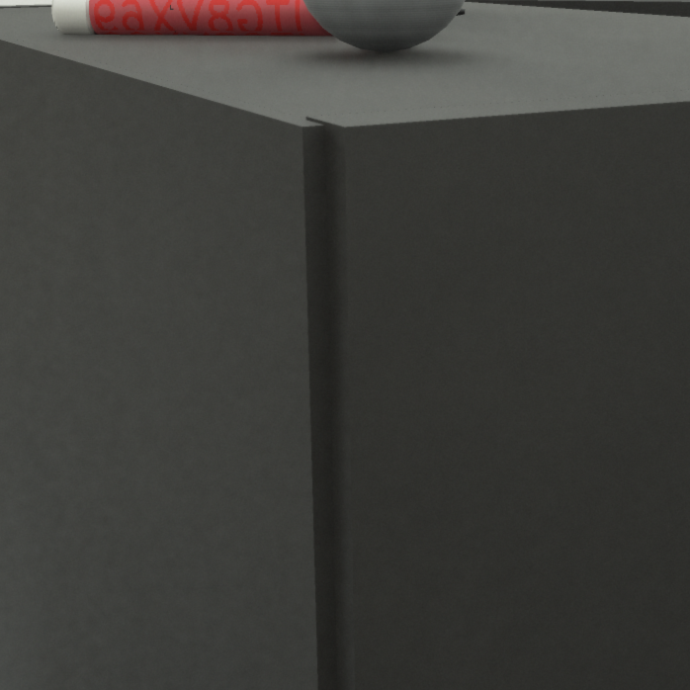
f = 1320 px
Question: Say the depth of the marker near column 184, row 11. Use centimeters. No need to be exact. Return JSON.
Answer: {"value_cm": 37}

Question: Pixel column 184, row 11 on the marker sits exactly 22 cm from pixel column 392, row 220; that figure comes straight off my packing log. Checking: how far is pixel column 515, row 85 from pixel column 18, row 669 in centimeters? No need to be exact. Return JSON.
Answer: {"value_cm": 39}

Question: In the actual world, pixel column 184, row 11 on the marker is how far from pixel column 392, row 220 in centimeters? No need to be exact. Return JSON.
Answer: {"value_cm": 22}

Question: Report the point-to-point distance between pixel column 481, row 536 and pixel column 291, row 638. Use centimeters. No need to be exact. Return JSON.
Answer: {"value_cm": 4}

